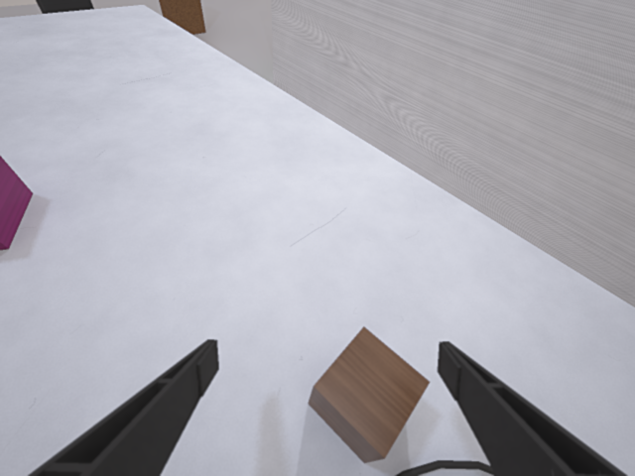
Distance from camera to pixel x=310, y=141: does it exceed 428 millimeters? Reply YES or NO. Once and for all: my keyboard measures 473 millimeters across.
NO.
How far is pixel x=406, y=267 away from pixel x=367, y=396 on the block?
112 millimeters.
